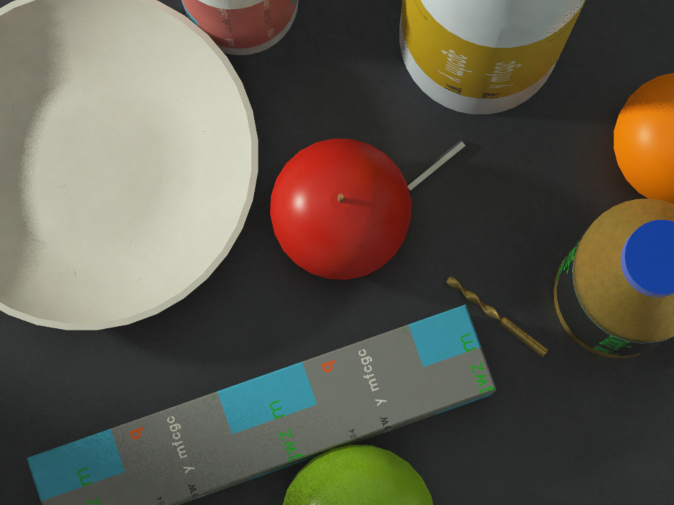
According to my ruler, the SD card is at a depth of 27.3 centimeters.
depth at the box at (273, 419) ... 100.1 centimeters
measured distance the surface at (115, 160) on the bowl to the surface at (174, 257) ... 5.5 centimeters
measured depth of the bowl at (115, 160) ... 105.6 centimeters
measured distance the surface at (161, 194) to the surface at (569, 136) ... 19.2 centimeters
